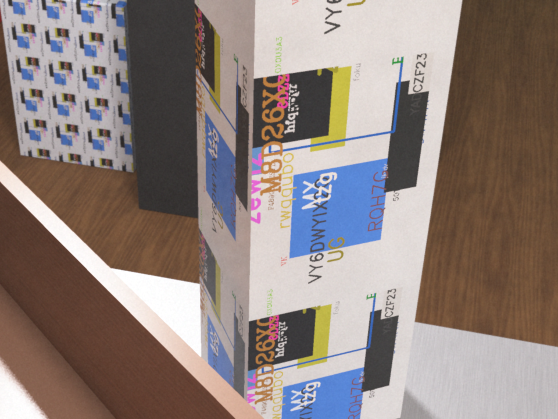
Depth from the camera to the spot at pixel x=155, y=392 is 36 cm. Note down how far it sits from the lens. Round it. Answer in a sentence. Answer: The z-distance from the camera to the spot at pixel x=155, y=392 is 36 cm.
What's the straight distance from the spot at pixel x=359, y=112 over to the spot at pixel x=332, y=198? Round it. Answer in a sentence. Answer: As the crow flies, the spot at pixel x=359, y=112 to the spot at pixel x=332, y=198 is 3 cm.
